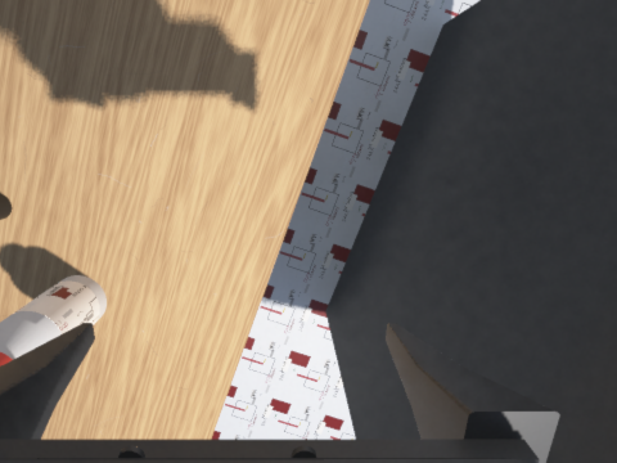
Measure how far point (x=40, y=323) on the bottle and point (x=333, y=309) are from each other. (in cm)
approximately 87.9 cm
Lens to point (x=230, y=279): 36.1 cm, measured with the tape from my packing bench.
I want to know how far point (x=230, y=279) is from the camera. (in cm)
36.1 cm
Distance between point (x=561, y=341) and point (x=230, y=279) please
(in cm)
approximately 29.7 cm
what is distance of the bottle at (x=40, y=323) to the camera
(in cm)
approximately 27 cm
